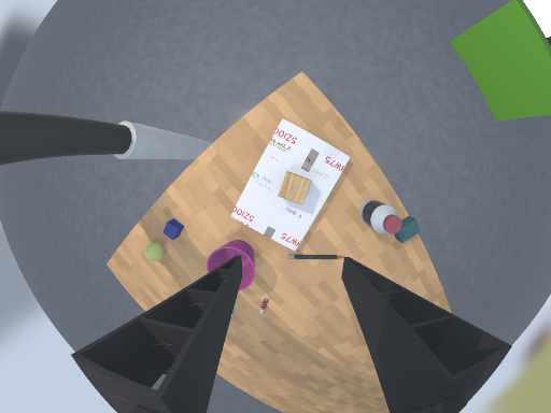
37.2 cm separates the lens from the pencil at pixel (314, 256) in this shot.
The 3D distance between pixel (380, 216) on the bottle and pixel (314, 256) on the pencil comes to 14 cm.
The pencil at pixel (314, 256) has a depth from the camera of 37.2 cm.
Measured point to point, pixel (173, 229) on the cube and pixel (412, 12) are 175.2 cm apart.
